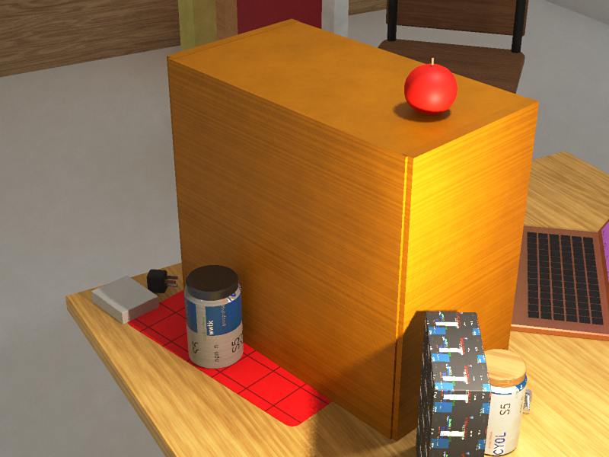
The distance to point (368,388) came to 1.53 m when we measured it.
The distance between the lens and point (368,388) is 1.53 m.
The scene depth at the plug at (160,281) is 1.87 m.
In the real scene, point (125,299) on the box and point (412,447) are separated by 0.62 m, point to point.
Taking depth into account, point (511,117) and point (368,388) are 0.46 m apart.
